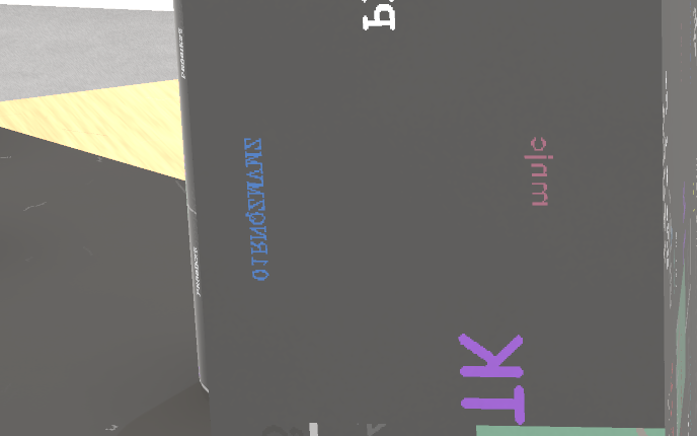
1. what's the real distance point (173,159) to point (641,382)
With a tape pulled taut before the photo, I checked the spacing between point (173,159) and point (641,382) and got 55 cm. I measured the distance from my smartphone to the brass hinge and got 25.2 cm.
You said it's 55 cm.
